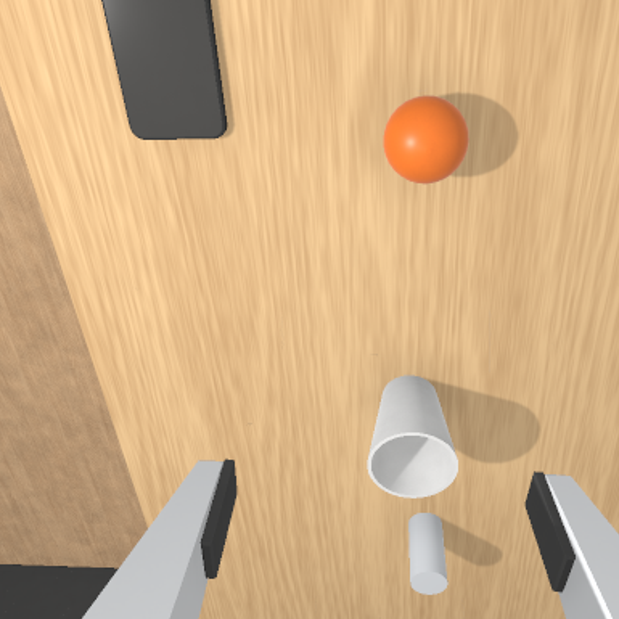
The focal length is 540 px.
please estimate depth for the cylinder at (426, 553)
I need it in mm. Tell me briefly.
Depth: 531 mm.
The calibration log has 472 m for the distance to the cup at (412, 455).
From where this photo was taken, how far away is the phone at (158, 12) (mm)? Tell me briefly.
I'd estimate 354 mm.
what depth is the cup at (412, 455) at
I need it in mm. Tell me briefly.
That 472 m doesn't fit this picture. I'd estimate 472 mm.
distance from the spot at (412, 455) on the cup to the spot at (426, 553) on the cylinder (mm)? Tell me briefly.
Looks like 129 mm.
